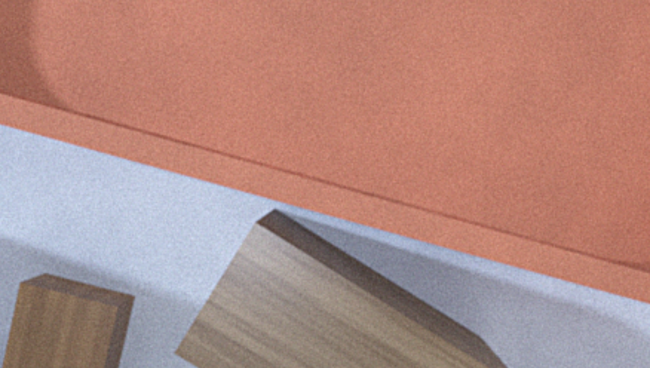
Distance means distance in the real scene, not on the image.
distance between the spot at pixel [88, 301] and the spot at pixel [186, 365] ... 1.4 inches.
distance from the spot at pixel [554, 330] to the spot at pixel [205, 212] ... 4.3 inches.
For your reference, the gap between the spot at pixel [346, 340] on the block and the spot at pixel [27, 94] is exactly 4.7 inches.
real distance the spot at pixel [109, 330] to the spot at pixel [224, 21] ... 3.7 inches.
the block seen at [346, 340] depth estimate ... 5.8 inches.
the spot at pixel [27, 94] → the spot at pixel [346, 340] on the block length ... 4.7 inches.
